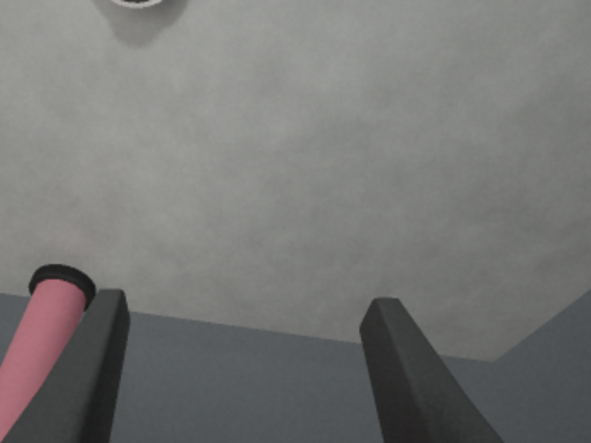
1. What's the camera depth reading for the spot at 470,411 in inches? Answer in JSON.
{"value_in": 3.5}
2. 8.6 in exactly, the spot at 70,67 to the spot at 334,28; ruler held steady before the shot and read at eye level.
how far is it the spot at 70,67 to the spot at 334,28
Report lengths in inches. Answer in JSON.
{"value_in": 8.6}
